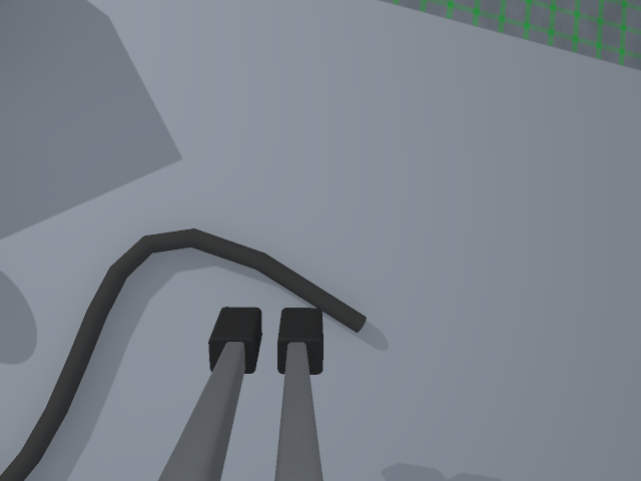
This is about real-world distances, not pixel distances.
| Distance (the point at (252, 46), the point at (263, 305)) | 9.6 cm |
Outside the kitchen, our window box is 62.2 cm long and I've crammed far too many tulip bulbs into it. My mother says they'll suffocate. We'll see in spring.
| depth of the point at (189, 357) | 16.3 cm |
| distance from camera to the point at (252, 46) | 18.2 cm |
